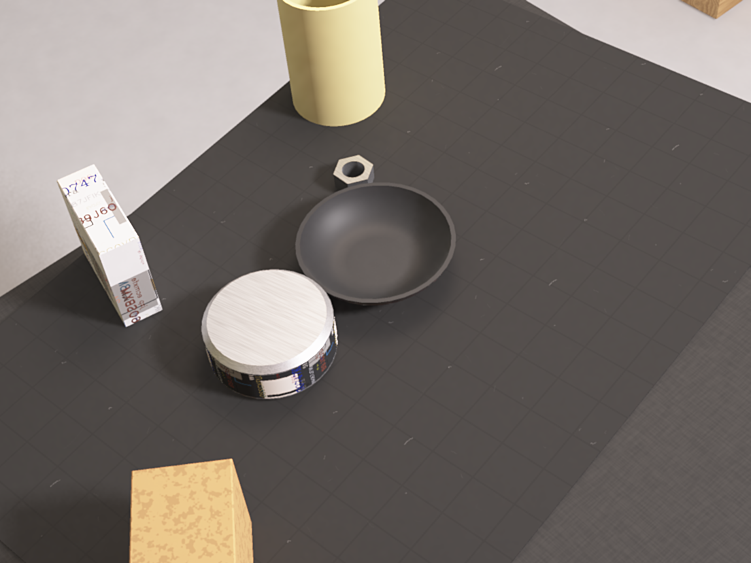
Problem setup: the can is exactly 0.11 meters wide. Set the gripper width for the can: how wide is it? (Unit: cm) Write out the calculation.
Physical size ≈ 11.0 cm (given)
So the width is 11.0 cm.
